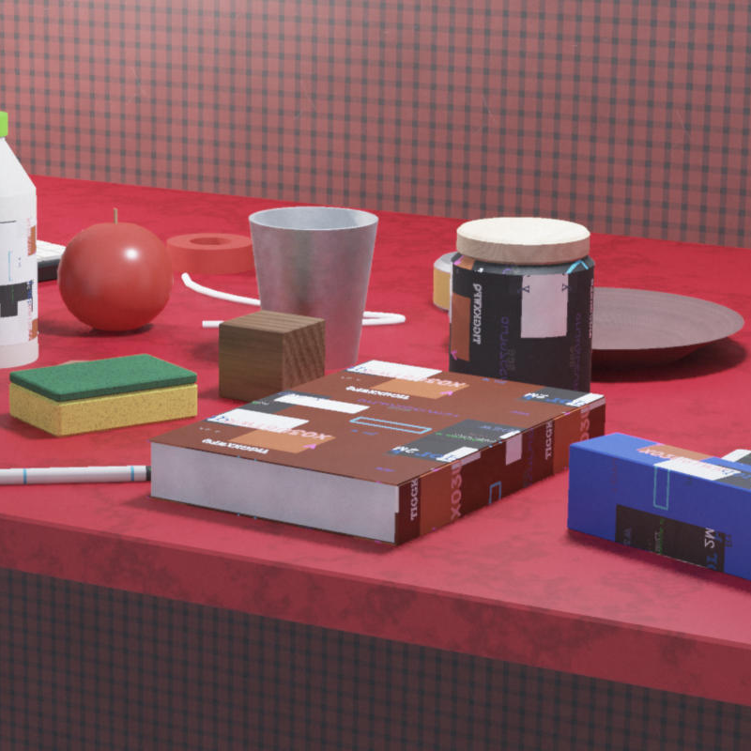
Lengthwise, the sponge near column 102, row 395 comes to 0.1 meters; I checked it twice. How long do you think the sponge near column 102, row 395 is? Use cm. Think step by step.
True size ~ 10.0 cm (from the question)
Answer: 10.0 cm
